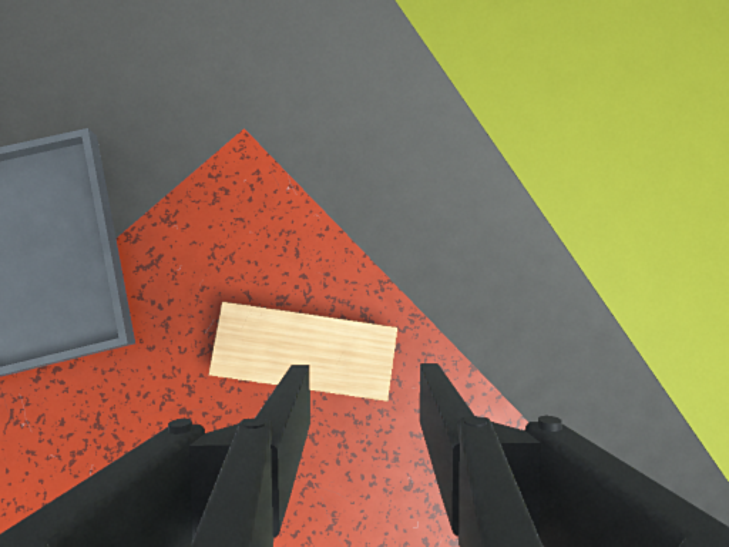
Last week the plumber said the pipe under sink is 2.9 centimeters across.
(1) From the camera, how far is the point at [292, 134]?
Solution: 38.8 centimeters.
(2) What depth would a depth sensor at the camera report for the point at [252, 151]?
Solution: 38.3 centimeters.
